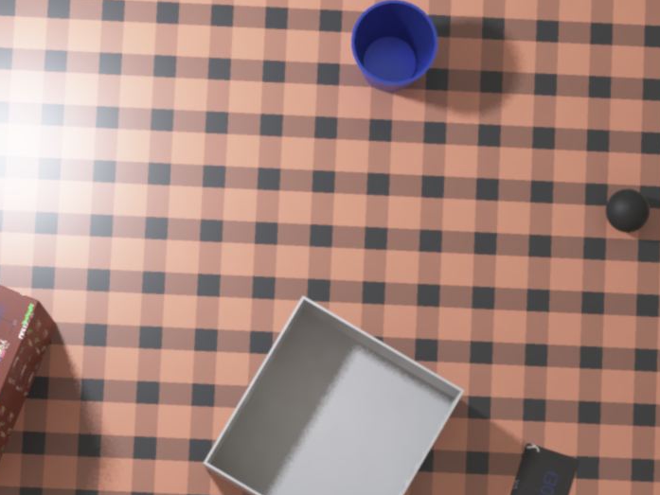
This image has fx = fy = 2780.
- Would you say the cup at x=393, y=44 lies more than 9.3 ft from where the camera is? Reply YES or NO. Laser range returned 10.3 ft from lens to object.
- YES.
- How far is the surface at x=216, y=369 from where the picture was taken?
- 10.1 ft.
